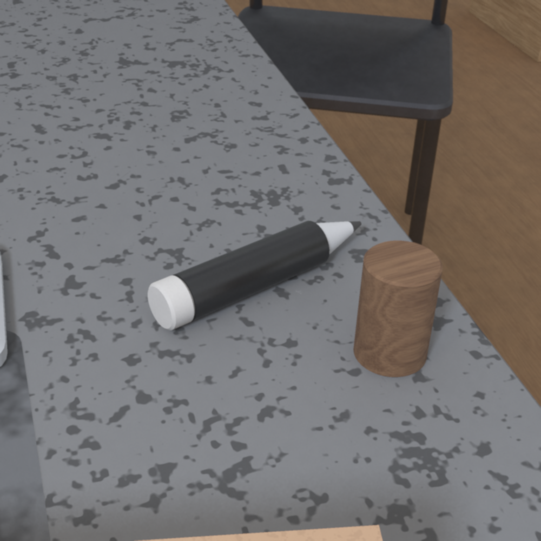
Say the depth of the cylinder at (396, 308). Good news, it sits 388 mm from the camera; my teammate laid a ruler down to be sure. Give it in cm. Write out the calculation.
Depth: about 38.8 cm (your figure)
So the depth is 38.8 cm.
